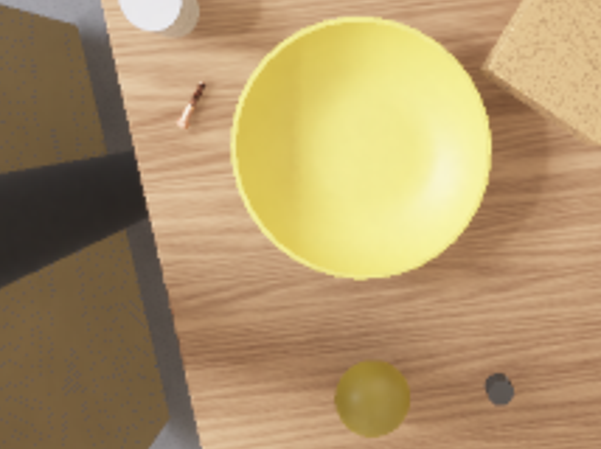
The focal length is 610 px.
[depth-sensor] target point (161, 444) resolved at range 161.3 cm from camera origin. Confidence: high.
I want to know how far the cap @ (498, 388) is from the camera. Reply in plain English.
The distance between the lens and the cap @ (498, 388) is 52.5 cm.

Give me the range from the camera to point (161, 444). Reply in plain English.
In camera coordinates, point (161, 444) has a depth of 161.3 cm.

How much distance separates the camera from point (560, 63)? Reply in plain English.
The distance from the camera to point (560, 63) is 44.3 cm.

